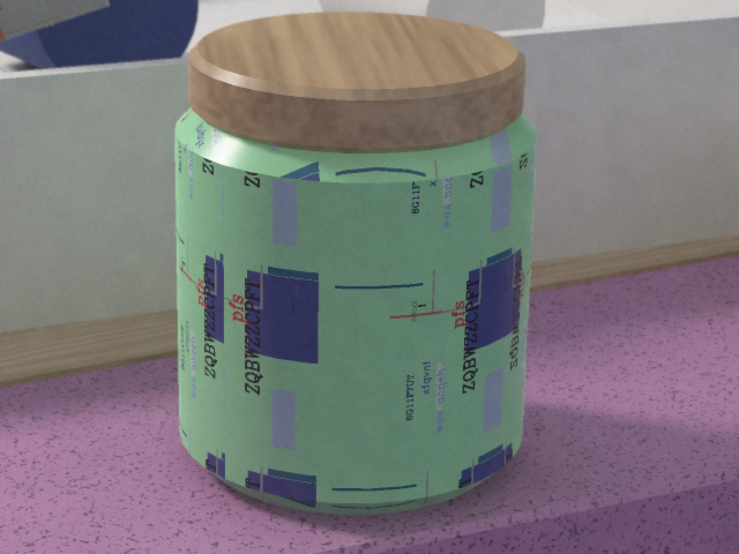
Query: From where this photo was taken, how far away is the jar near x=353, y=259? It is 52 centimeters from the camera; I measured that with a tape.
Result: The depth is 52 centimeters.
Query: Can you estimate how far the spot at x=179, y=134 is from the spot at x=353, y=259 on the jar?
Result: I get 6.6 centimeters.
